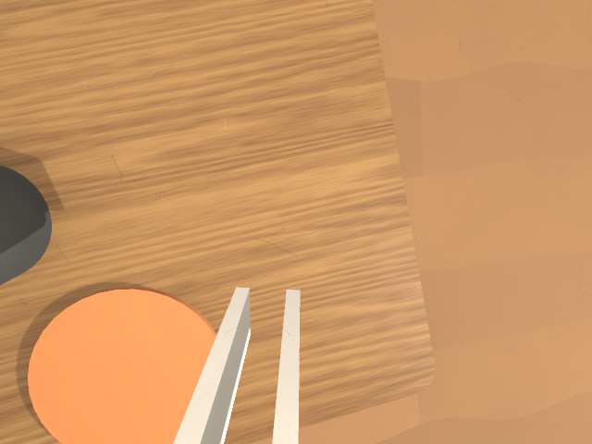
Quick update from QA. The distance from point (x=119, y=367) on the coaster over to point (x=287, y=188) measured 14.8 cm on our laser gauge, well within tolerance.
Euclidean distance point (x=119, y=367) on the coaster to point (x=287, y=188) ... 14.8 cm
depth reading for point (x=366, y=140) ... 18.7 cm
